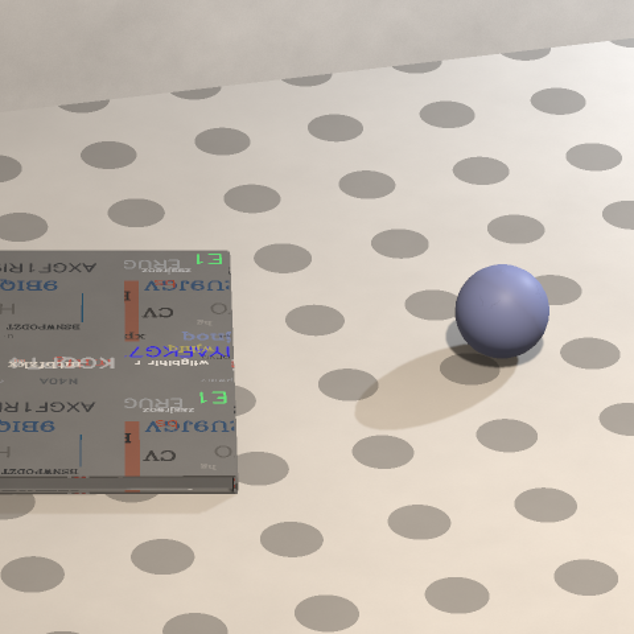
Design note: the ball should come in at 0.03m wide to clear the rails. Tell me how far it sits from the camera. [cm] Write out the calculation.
Physical size ≈ 4.2 cm
Edge pixels: (456, 311), (548, 311)
Apparent size = 548 − 456 = 92 px
Focal length ≈ 5100 px
Depth = focal length × physical size ÷ apparent size = 5100 × 4.2 ÷ 92 = 232.8 cm
